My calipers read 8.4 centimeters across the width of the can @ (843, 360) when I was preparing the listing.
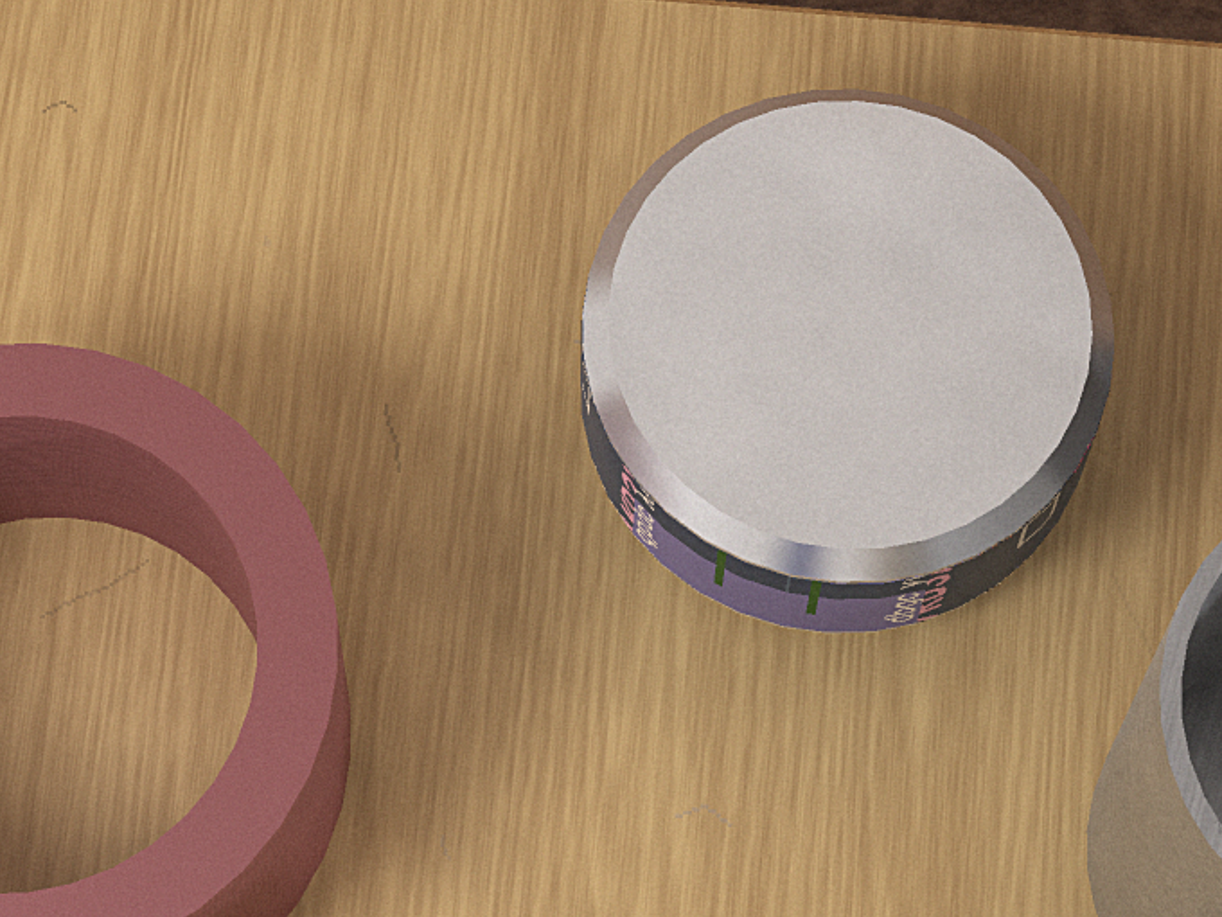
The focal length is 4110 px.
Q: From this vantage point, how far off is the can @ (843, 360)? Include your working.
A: Physical size ≈ 8.4 cm (your figure)
Endpoints: (581, 361), (1111, 361)
Size in pixels = 1111 − 581 = 530 px
Distance = focal length × physical size ÷ size in pixels = 4110 × 8.4 ÷ 530 = 65.1 cm
